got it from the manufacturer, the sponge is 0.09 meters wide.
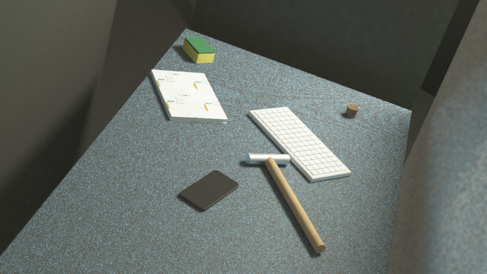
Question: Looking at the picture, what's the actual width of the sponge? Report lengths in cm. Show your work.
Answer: Real size ≈ 9.0 cm, as given
Answer: 9.0 cm
